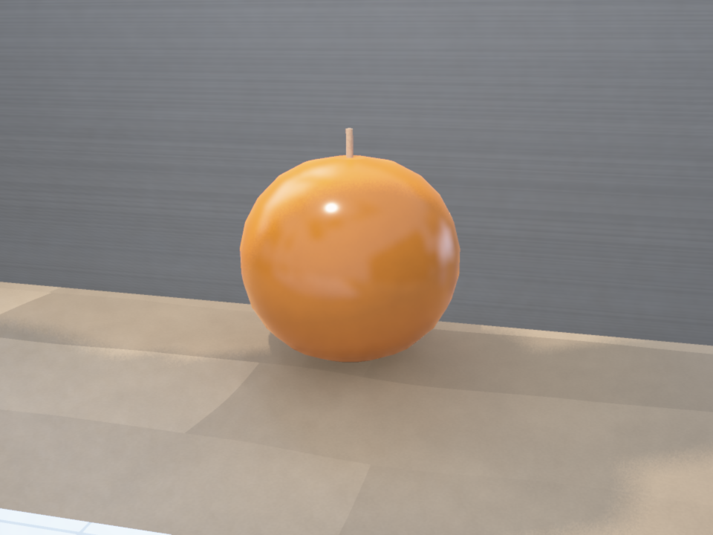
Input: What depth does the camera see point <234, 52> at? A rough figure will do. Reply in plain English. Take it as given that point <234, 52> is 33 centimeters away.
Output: The distance from the camera to point <234, 52> is 33 centimeters.
